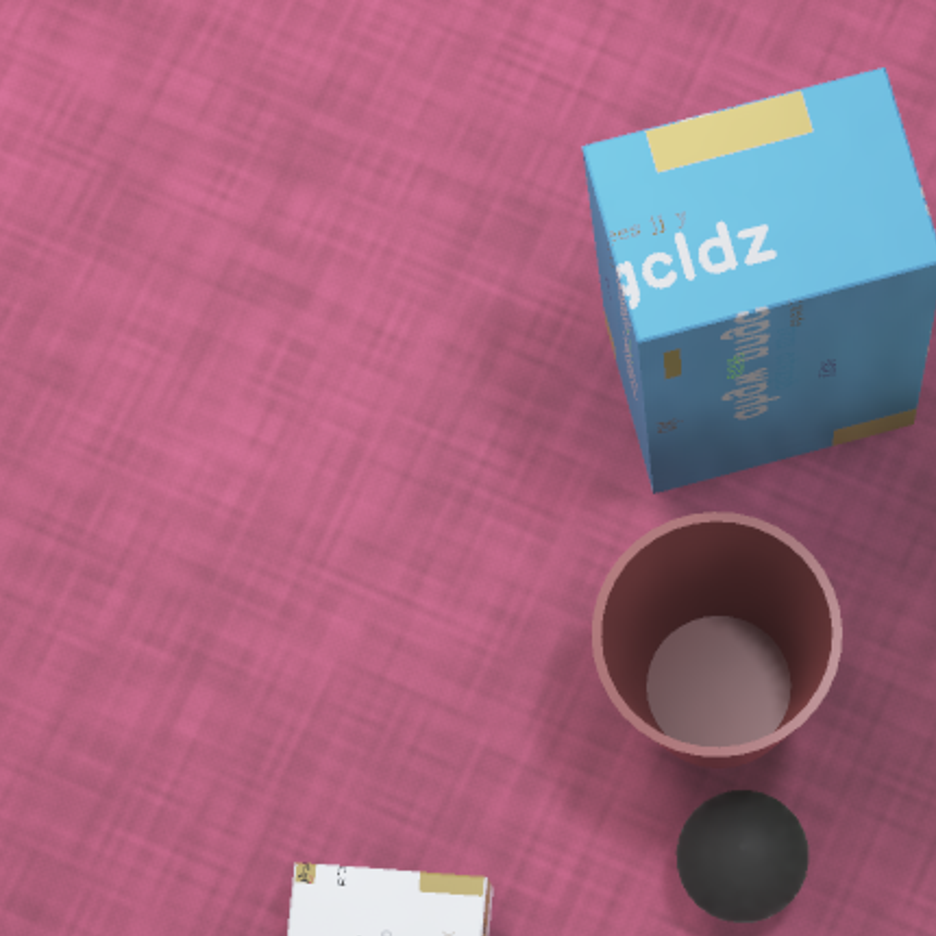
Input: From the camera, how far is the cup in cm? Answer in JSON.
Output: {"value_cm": 107.2}
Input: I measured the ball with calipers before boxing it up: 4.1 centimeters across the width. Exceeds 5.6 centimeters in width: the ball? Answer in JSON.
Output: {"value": false}
